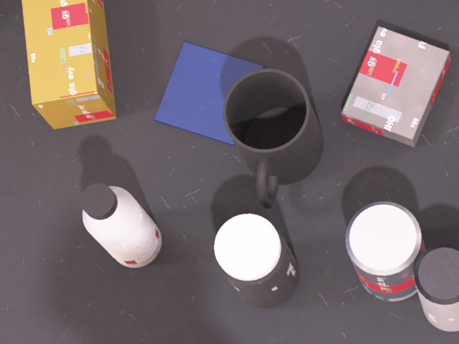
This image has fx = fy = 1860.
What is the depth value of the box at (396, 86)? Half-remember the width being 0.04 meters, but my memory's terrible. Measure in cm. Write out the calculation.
Real span ≈ 7.6 cm
Endpoints: (359, 70), (433, 101)
Apparent span = sqrt((433 - 359)^2 + (101 - 70)^2) = 80 px
Depth = focal length * real span / apparent span = 1860 * 7.6 / 80 = 176.7 cm
